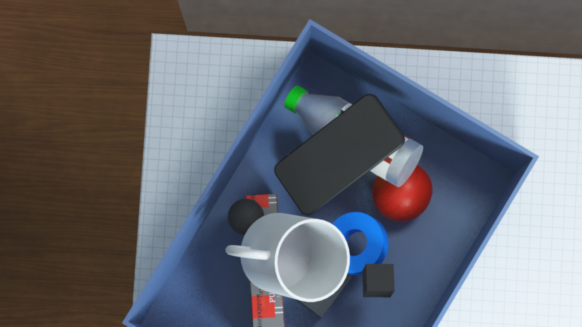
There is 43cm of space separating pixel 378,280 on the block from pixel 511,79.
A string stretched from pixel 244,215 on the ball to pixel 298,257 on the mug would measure 11cm.
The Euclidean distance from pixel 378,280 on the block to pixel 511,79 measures 43cm.
